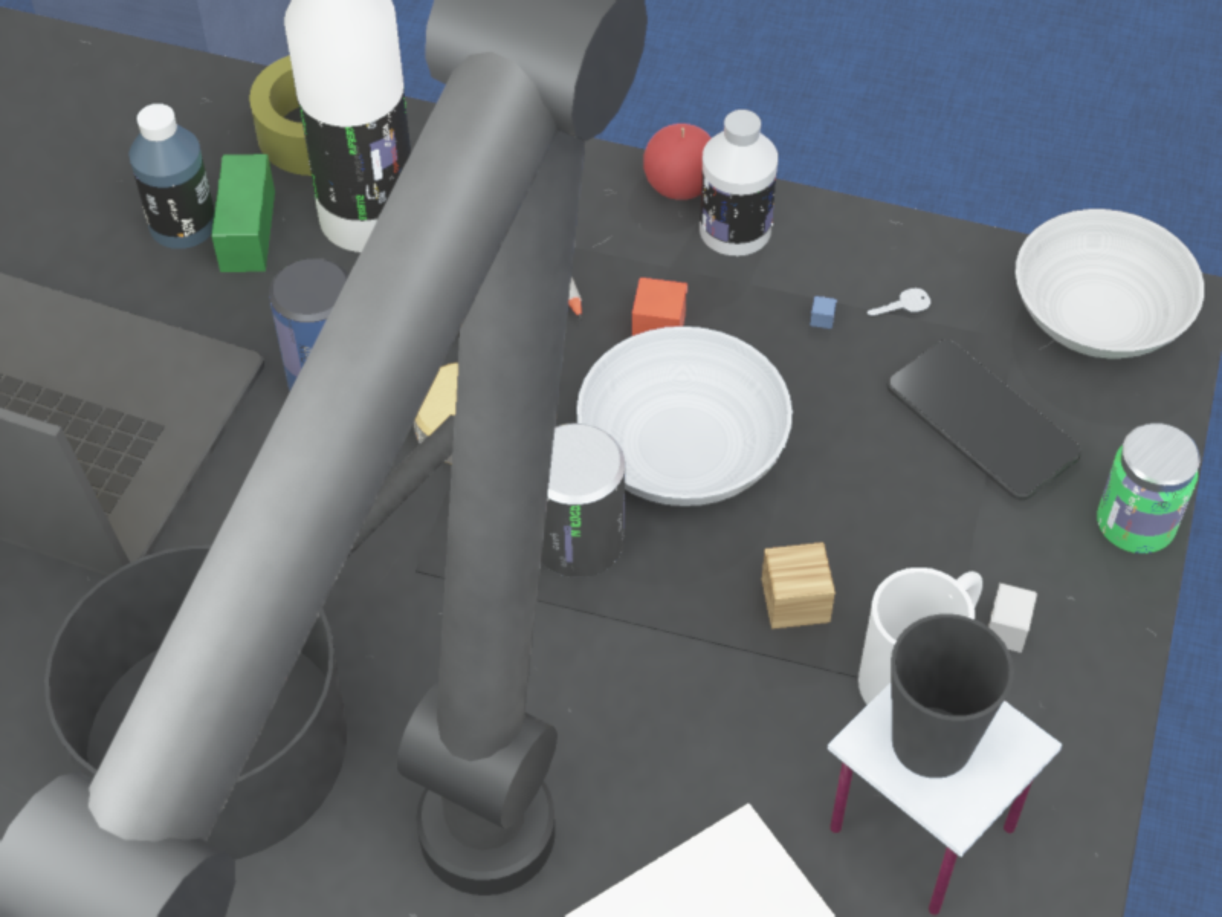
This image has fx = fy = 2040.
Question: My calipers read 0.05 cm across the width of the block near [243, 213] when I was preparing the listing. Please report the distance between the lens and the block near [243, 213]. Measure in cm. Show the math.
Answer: 0.05 cm can't be right, so I'll go by the picture.
Physical size ≈ 4.7 cm
Edge pixels: (216, 210), (271, 216)
Apparent size = √((271 - 216)² + (216 - 210)²) = 55 px
Depth = focal length × physical size / apparent size = 2040 × 4.7 / 55 = 174.3 cm
